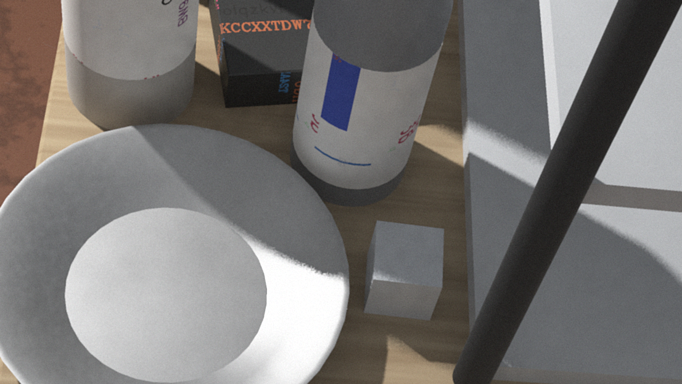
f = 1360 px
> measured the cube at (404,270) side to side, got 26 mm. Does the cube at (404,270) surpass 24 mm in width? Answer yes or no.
Yes
